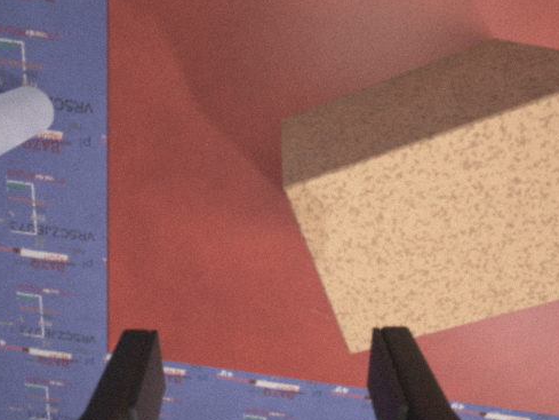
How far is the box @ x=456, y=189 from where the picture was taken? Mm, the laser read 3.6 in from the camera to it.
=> The depth is 3.6 in.
